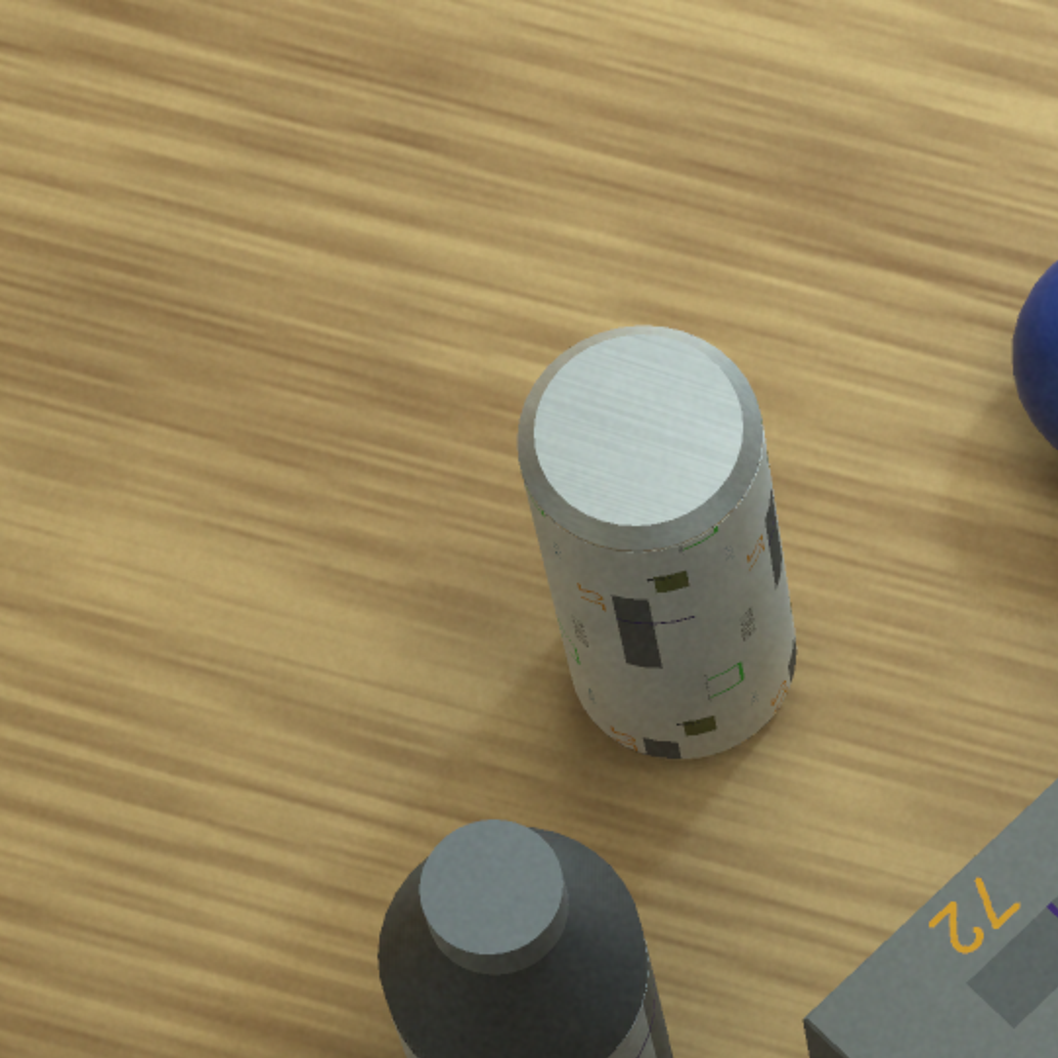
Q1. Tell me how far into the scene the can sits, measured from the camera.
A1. 1.37 meters

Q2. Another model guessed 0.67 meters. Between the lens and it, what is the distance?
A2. 1.37 meters

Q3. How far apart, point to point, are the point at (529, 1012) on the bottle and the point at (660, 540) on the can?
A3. 0.1 meters

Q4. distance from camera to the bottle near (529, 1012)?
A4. 1.36 meters

